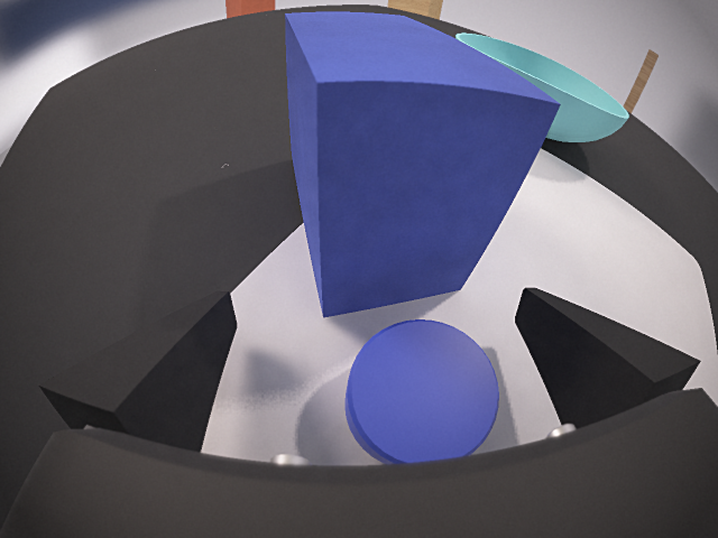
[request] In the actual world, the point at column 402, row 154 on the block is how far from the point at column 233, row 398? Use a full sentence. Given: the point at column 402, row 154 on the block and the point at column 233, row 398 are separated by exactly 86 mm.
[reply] Going straight from the point at column 402, row 154 on the block to the point at column 233, row 398 covers 86 mm.
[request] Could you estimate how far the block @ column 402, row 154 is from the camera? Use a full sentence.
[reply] The camera is separated from the block @ column 402, row 154 by 58 mm.
